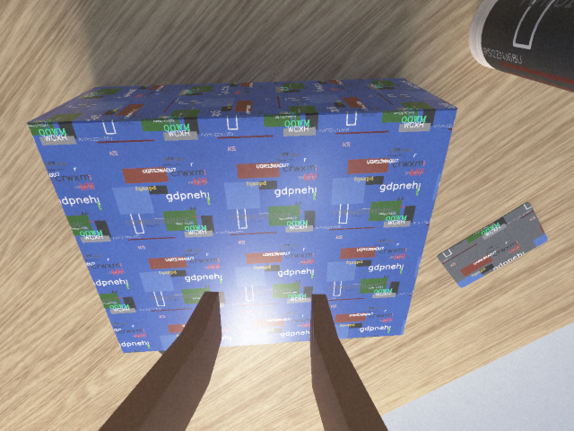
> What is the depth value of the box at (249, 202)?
approximately 18.3 cm
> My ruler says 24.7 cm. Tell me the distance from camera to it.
24.7 cm
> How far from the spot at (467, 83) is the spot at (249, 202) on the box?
approximately 23.1 cm
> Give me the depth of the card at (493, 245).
approximately 41.7 cm
